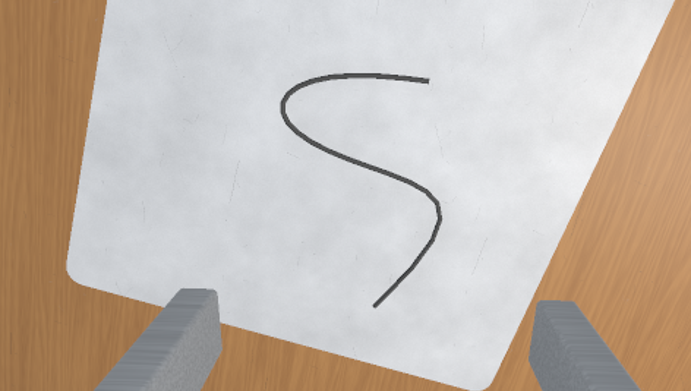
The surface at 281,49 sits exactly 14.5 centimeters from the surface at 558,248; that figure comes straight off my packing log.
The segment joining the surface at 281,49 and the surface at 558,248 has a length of 14.5 centimeters.
